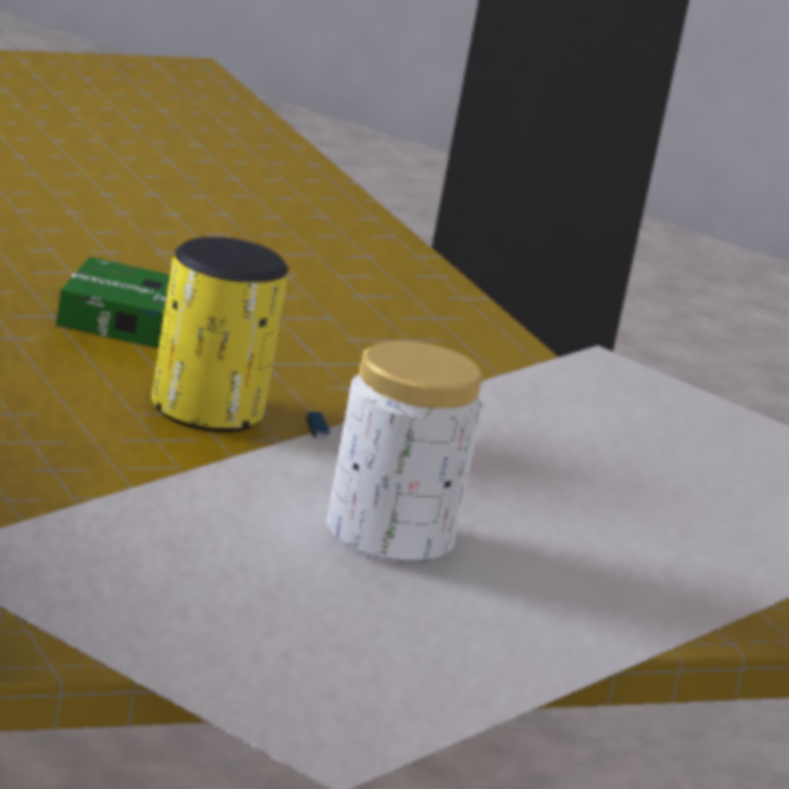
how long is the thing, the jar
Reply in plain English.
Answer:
About 0.13 m, I think.
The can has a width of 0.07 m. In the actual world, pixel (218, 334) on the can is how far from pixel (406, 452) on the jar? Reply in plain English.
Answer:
Straight line: 0.2 m.
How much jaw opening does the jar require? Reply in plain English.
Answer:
0.07 m
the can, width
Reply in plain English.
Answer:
I'll go with the given 0.07 m.
